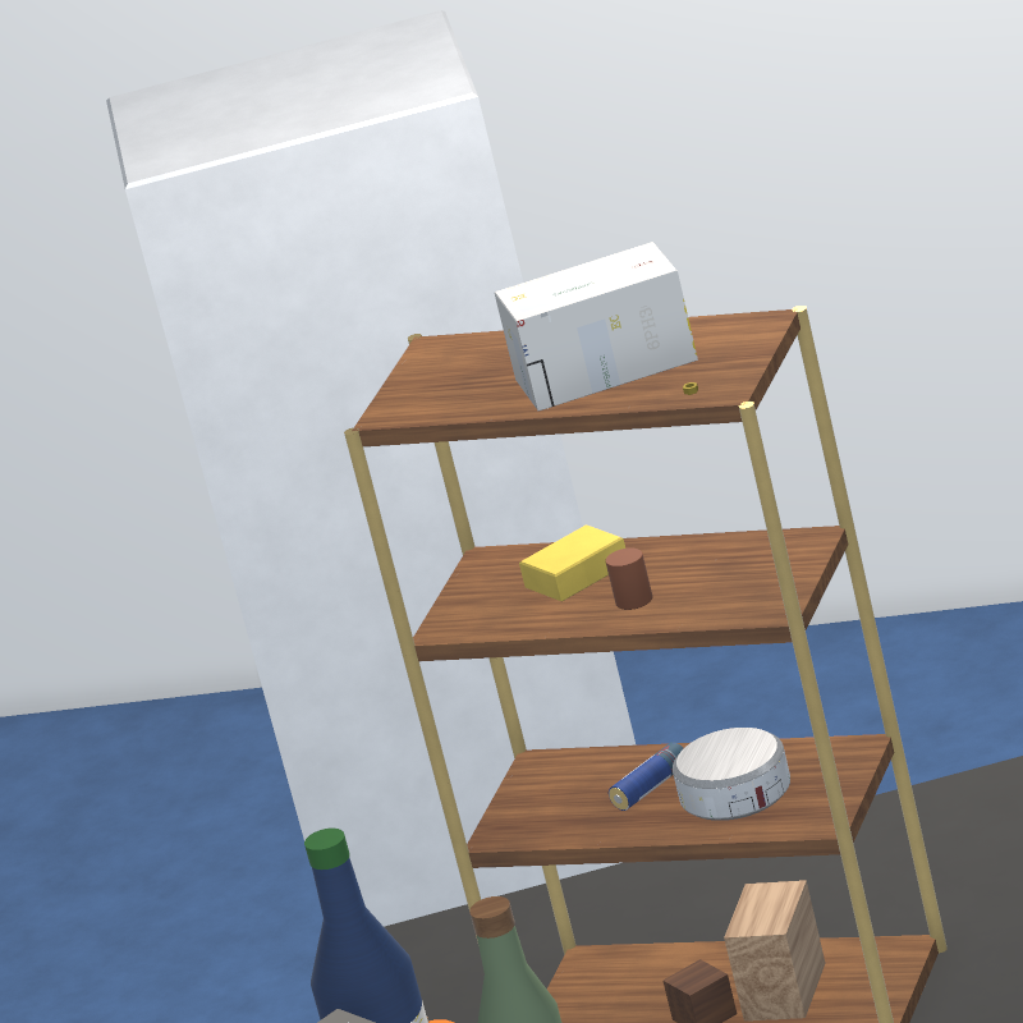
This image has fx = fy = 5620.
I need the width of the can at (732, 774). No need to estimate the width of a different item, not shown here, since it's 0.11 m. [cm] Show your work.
Distance from the camera: about 418.4 cm
Edges: (676, 787), (785, 760)
Size in pixels = sqrt((785 - 676)^2 + (787 - 760)^2) = 112 px
Physical size = distance from the camera * size in pixels / focal length = 418.4 * 112 / 5620 = 8.3 cm
